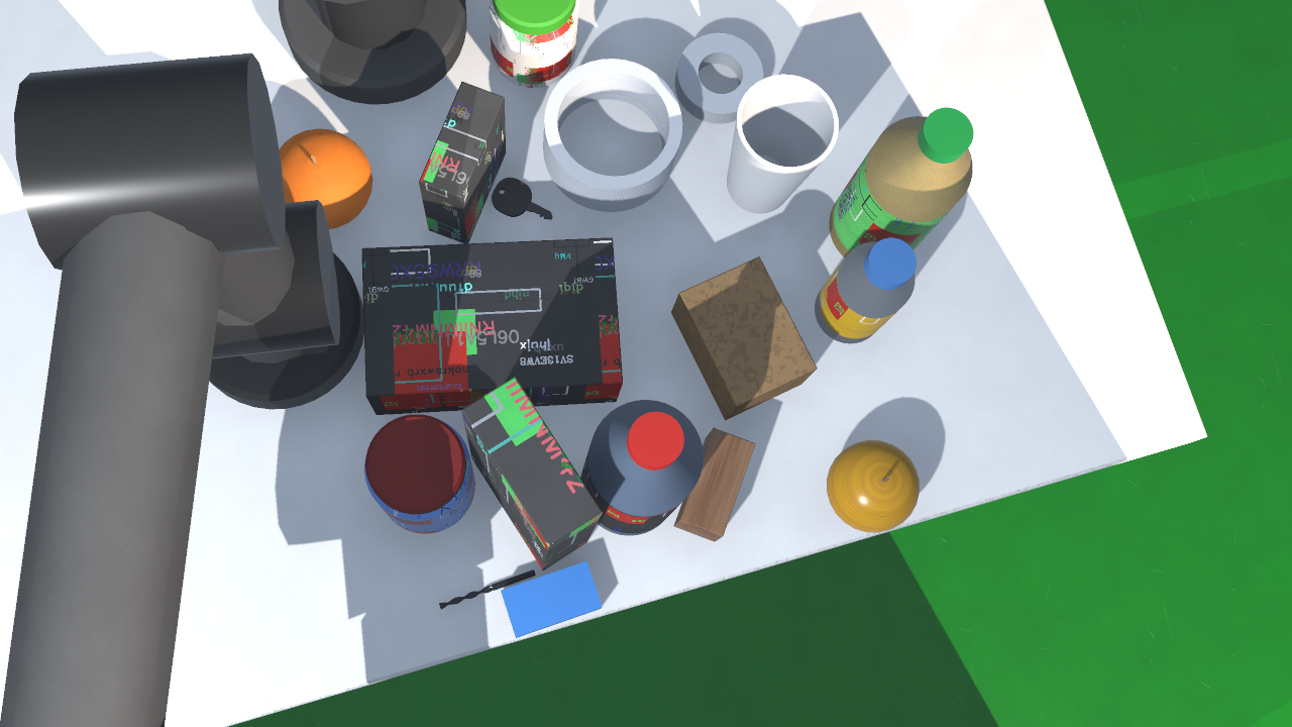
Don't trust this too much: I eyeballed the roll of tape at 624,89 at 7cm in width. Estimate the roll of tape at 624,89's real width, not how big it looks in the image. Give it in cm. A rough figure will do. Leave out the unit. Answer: 9
